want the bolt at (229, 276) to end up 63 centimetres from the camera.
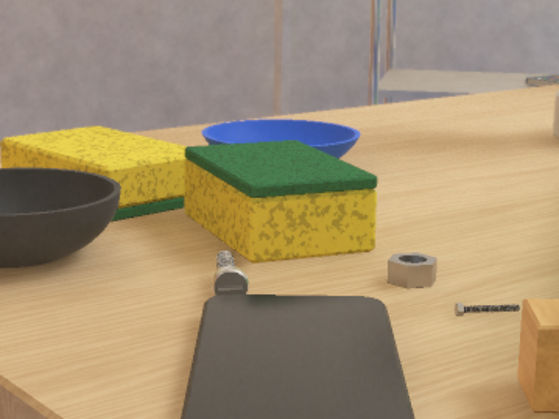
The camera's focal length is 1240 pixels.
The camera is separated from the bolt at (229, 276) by 50 centimetres.
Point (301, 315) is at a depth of 46 centimetres.
